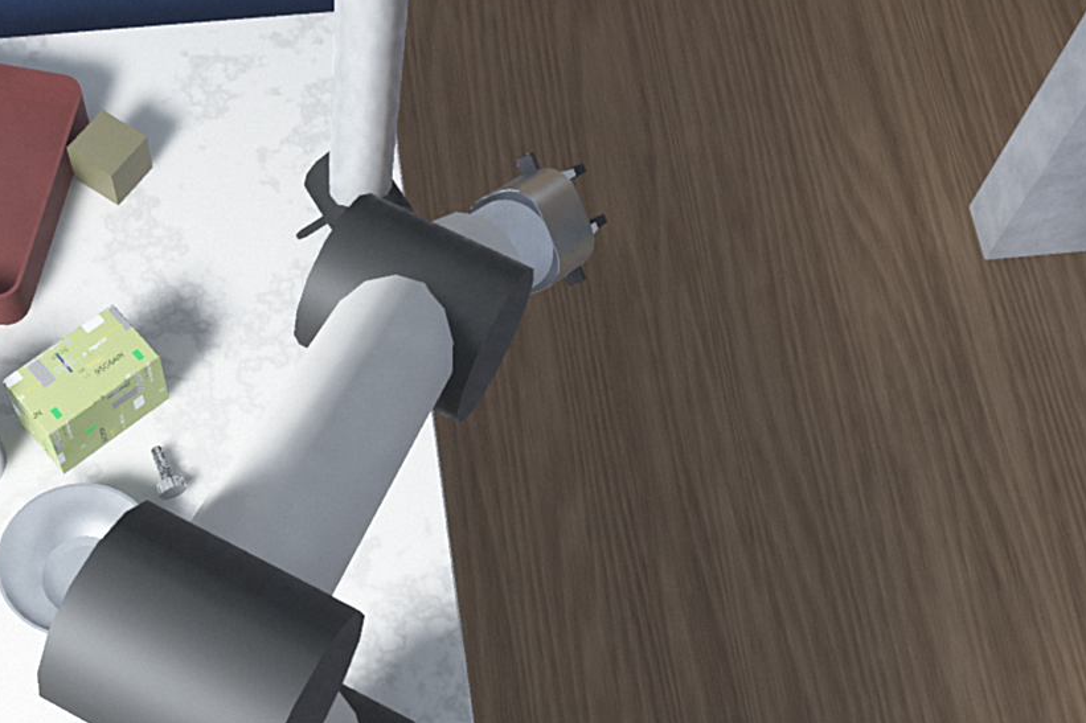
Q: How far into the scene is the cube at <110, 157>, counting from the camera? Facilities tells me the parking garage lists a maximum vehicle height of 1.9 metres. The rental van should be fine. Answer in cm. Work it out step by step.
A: Real size ≈ 6.5 cm
Edges: (82, 132), (138, 181)
Size in the image = √((138 − 82)² + (181 − 132)²) = 74 px
Focal length ≈ 1730 px
Depth = focal length × real size / size in the image = 1730 × 6.5 / 74 = 152.0 cm
